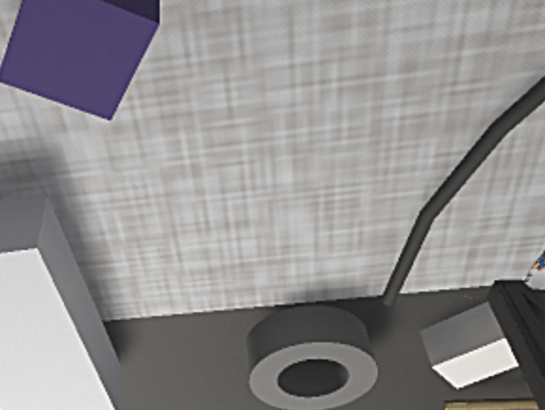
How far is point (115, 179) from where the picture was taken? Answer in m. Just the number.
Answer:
0.238
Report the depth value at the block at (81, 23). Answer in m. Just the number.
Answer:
0.156
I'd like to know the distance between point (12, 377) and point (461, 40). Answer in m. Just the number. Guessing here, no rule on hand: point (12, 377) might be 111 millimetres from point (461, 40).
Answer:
0.217
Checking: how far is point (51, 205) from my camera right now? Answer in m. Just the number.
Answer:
0.242
